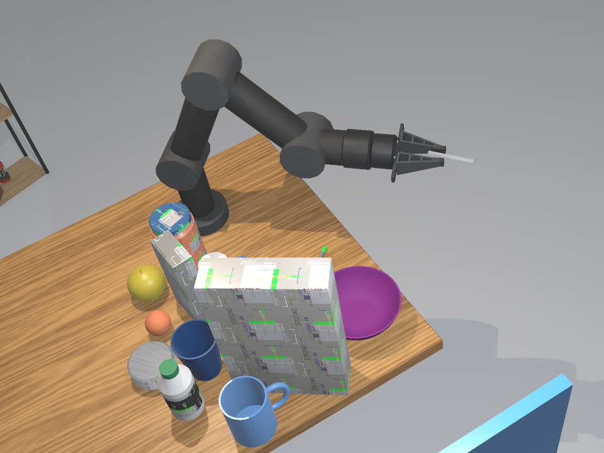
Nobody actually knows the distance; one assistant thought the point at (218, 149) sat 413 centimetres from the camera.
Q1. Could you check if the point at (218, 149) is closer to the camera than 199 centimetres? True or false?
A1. false

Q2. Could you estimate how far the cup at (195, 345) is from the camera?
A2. 136 centimetres

